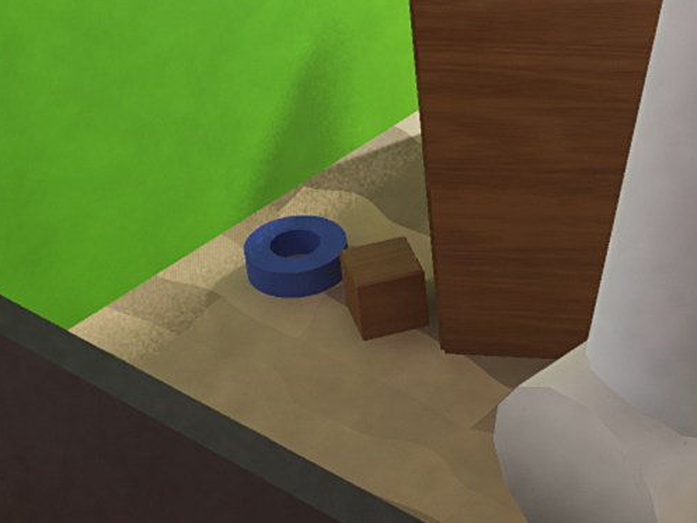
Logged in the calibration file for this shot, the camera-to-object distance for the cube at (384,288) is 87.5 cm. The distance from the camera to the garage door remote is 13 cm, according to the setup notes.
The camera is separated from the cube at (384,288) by 87.5 cm.
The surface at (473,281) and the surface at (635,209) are 30.6 cm apart.
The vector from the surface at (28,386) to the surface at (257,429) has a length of 16.9 cm.
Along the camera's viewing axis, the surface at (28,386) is 69.4 cm out.
